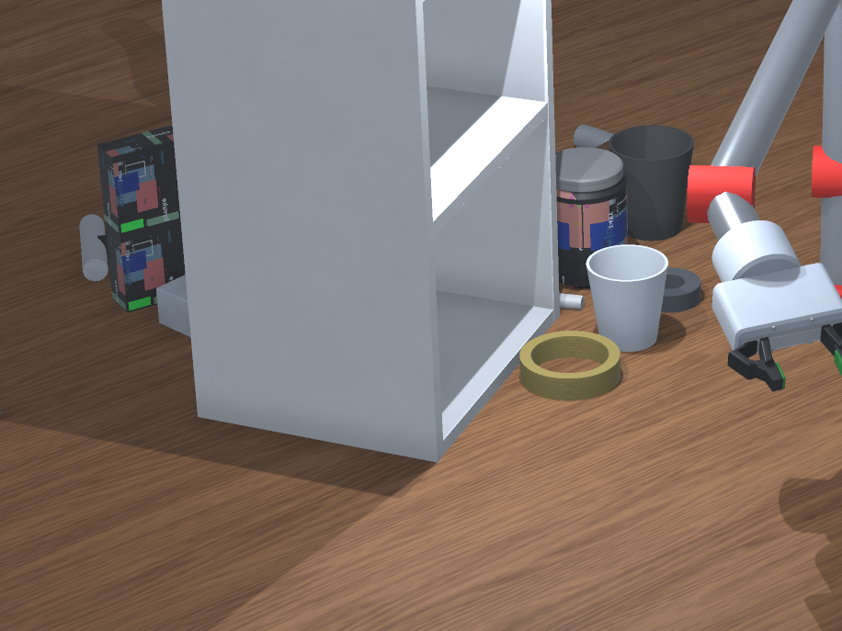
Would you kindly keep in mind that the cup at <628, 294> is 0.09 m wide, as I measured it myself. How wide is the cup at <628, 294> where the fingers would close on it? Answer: 0.09 m
